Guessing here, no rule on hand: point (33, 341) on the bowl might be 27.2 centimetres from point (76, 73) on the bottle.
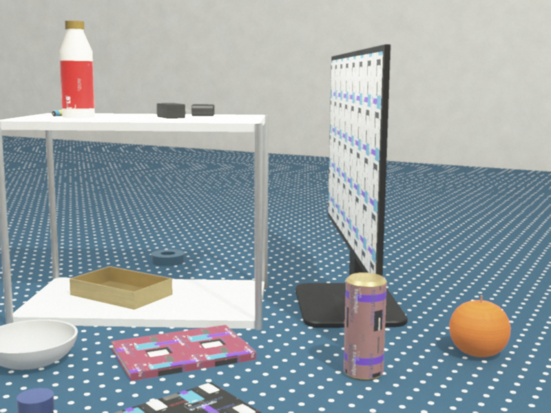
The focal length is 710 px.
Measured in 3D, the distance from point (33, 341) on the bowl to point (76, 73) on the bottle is 42.3 centimetres.
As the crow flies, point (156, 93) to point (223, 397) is 343.4 centimetres.
